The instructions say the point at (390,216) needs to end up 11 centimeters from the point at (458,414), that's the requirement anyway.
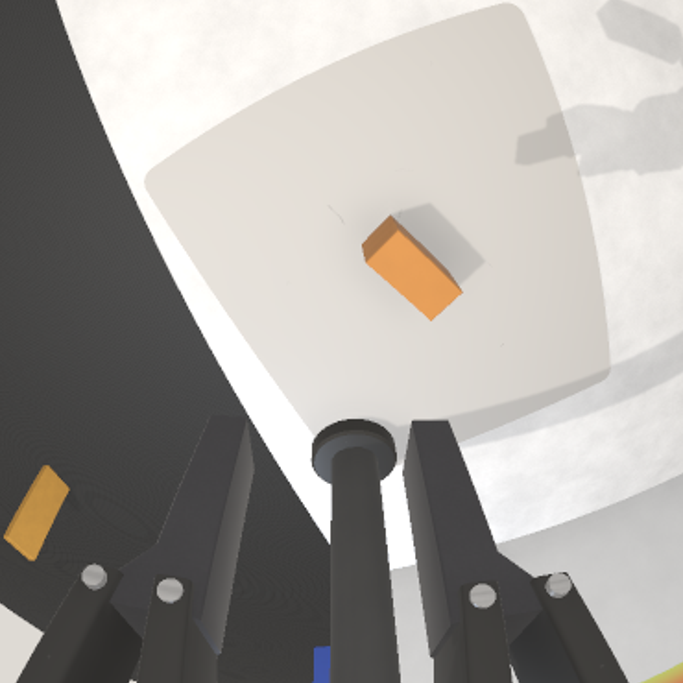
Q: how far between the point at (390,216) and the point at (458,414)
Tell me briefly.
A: Looks like 22 centimeters.
